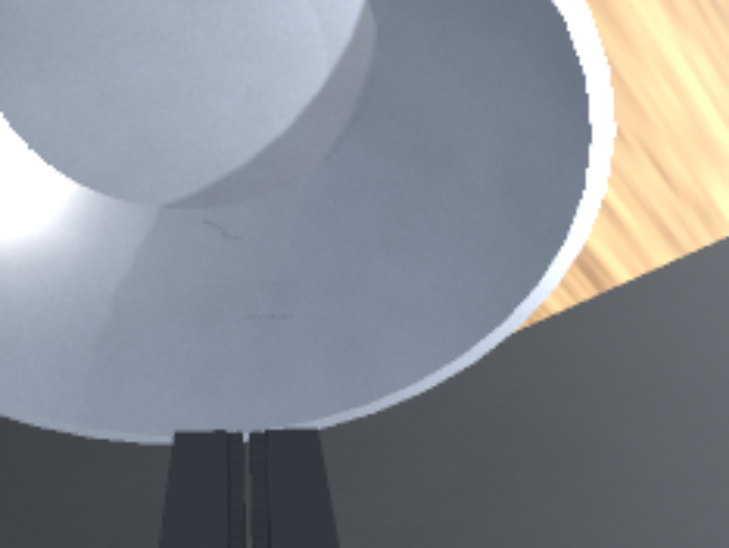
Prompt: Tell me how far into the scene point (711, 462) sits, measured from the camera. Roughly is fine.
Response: 11 inches.

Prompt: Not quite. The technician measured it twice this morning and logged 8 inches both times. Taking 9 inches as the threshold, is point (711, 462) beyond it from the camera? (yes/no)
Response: no

